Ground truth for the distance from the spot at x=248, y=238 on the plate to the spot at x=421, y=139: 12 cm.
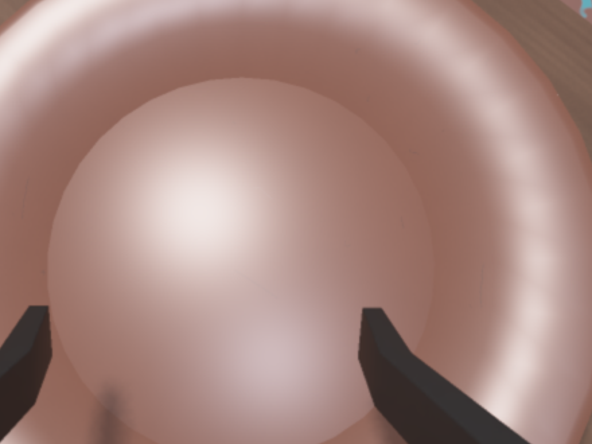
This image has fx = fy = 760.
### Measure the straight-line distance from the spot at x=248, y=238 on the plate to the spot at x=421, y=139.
Taking depth into account, the spot at x=248, y=238 on the plate and the spot at x=421, y=139 are 12 cm apart.

